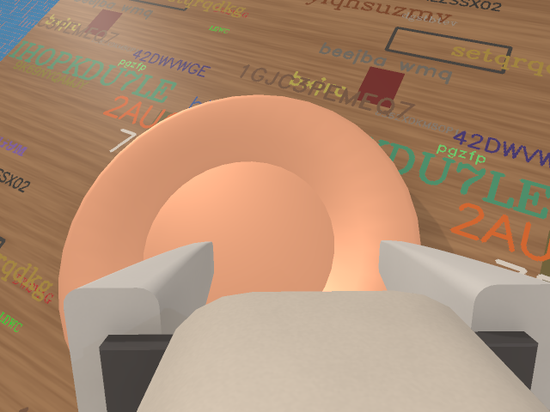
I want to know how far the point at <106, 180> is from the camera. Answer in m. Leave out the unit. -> 0.244
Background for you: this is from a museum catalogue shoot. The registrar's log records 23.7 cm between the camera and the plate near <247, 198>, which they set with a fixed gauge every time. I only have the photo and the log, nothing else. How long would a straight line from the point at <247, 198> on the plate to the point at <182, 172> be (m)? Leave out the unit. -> 0.05
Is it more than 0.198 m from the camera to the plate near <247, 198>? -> yes
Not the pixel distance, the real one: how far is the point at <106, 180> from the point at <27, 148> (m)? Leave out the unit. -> 0.103
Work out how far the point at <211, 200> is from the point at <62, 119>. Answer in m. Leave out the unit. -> 0.16
